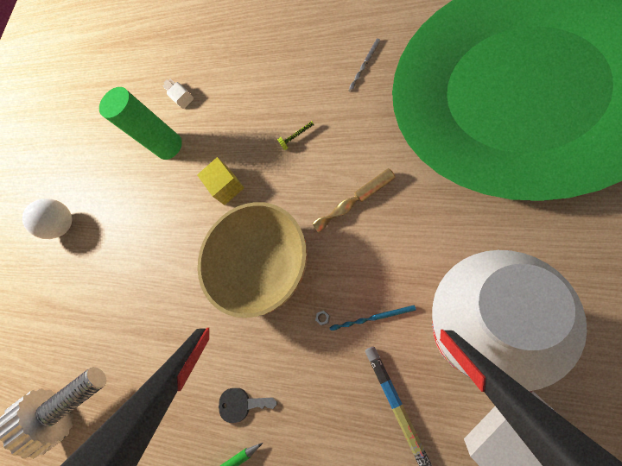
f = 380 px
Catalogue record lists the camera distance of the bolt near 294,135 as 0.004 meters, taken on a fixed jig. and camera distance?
About 0.341 meters, going by the photo. Is 0.004 meters a typo?
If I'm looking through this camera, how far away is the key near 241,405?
0.287 meters
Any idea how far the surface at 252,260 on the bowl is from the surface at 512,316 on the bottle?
0.222 meters
